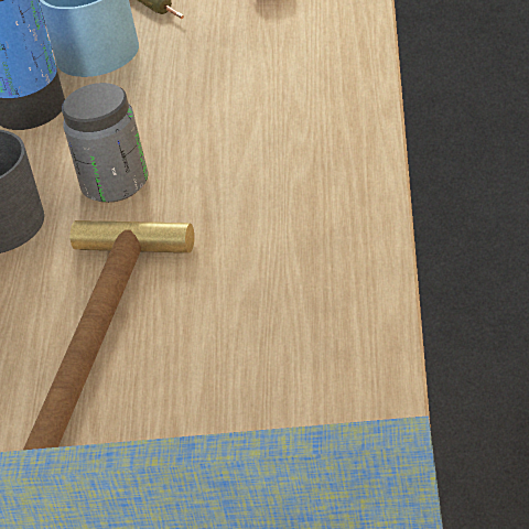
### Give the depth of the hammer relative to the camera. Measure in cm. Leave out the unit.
143

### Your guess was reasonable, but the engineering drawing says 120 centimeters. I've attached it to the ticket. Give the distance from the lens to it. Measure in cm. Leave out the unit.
120

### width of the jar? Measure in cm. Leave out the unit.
5

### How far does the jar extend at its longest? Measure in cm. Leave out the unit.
9

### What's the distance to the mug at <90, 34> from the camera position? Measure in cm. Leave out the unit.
145

